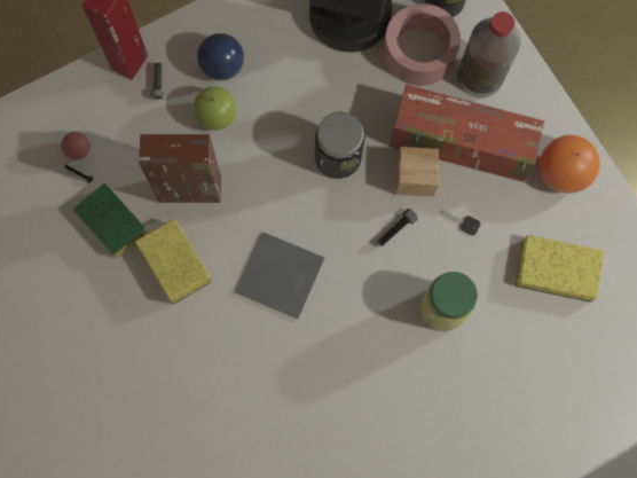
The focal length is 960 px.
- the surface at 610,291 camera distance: 131.2 centimeters
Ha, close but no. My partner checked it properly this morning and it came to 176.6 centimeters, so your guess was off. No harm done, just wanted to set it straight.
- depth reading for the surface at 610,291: 176.6 centimeters
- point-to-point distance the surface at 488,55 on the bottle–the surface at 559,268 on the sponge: 40.2 centimeters
